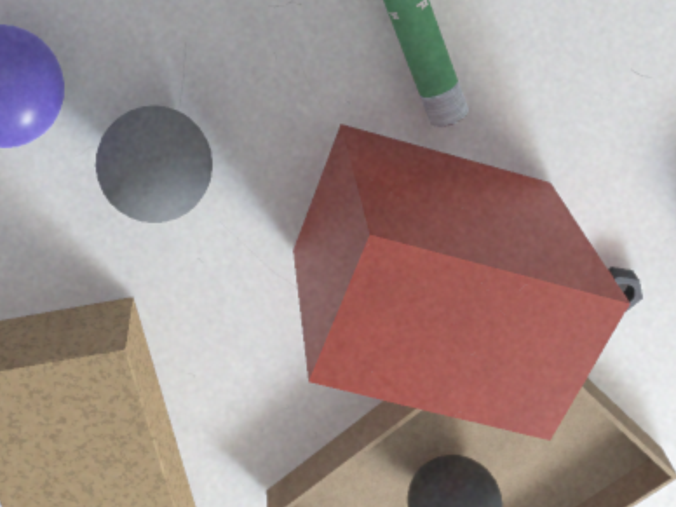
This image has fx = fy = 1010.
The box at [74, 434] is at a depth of 400mm.
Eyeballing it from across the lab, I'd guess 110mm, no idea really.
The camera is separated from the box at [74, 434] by 400mm.
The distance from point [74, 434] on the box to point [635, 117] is 251mm.
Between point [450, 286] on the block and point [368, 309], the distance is 26mm.
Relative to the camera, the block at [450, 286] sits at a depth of 322mm.
